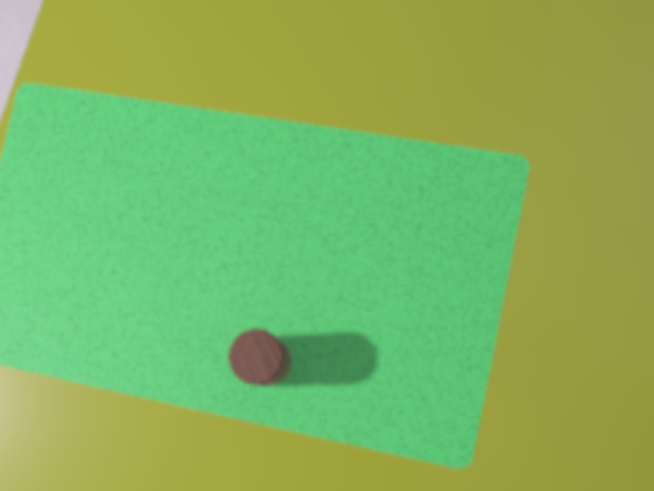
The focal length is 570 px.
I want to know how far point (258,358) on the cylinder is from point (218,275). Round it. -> Approximately 4in.
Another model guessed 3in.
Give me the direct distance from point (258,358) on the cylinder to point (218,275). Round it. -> Somewhere around 4in.
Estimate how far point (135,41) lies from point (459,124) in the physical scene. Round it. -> Somewhere around 11in.
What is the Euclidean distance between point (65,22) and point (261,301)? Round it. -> Around 11in, point to point.
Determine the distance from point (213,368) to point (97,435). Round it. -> Somewhere around 4in.
